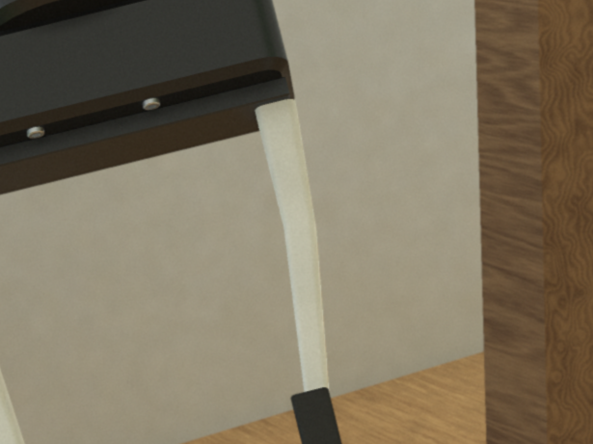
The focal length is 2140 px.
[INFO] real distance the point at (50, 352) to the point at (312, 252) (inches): 138
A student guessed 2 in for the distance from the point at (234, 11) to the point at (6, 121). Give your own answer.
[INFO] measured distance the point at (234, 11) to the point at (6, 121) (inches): 3
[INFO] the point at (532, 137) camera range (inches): 92
